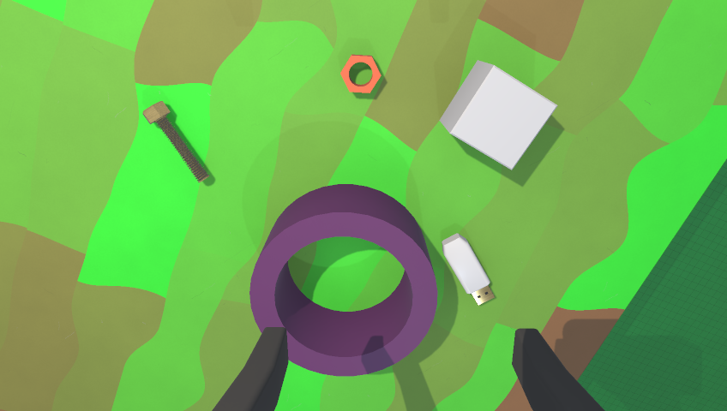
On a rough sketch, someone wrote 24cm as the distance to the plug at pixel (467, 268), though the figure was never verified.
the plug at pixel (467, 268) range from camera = 30.5cm
